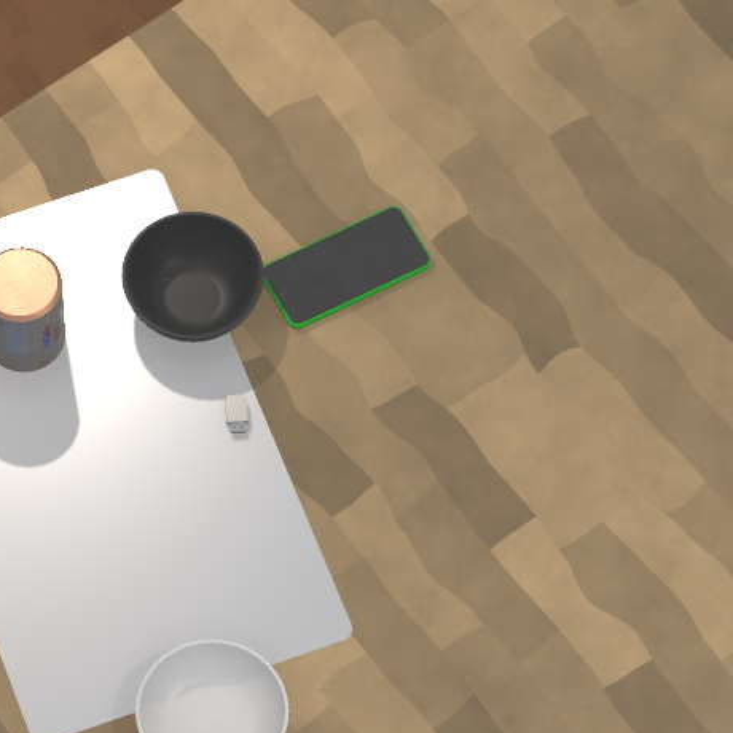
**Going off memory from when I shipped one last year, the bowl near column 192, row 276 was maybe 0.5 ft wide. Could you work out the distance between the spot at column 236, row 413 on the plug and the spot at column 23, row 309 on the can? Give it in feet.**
roughly 0.7 ft

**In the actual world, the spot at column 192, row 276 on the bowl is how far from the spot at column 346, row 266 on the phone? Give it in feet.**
roughly 0.5 ft

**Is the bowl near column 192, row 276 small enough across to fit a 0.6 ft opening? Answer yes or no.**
yes

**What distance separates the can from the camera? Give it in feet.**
roughly 11.1 ft

